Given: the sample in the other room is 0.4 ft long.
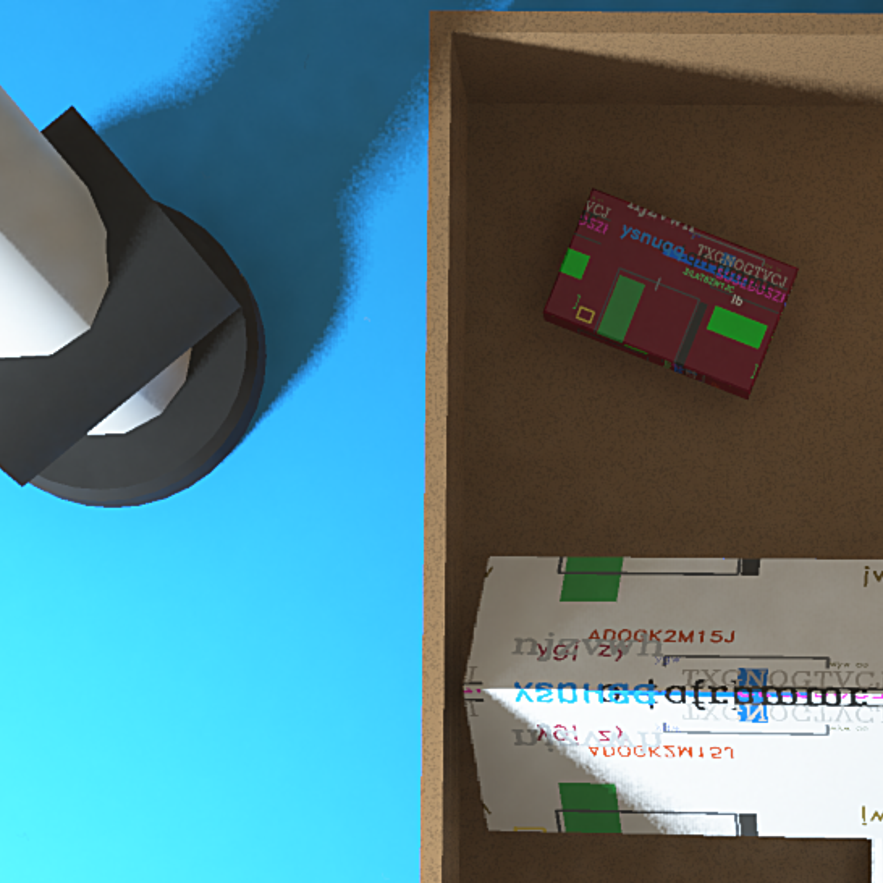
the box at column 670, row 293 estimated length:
0.3 ft.
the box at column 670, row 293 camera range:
4.2 ft.
